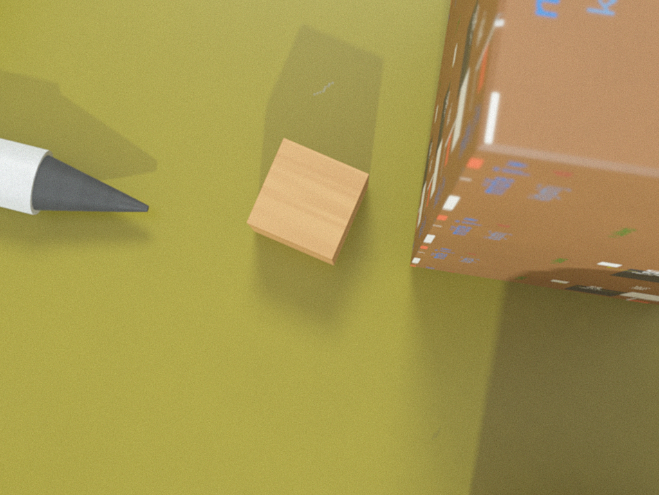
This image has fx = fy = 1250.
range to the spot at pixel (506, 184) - 16 cm
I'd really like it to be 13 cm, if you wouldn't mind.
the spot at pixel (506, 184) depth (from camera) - 16 cm
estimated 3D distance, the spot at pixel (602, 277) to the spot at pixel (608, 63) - 14 cm
